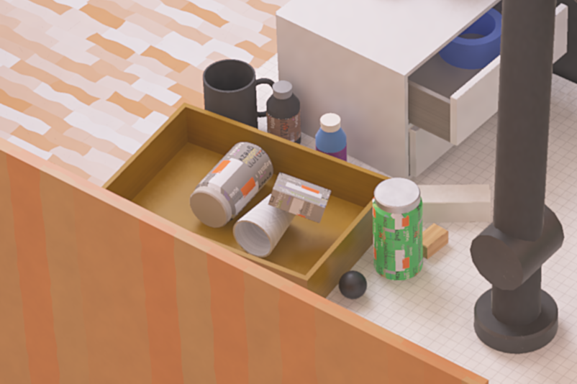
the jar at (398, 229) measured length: 0.16 m
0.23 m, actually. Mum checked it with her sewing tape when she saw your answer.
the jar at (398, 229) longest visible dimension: 0.23 m
